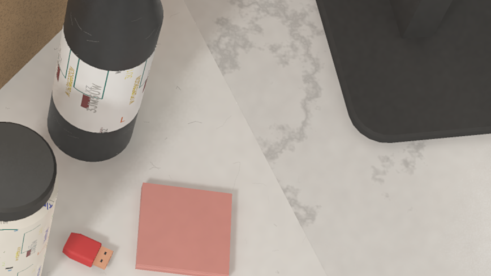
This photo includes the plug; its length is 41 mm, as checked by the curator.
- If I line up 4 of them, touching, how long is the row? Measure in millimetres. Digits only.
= 164
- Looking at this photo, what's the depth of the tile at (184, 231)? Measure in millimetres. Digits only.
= 1349
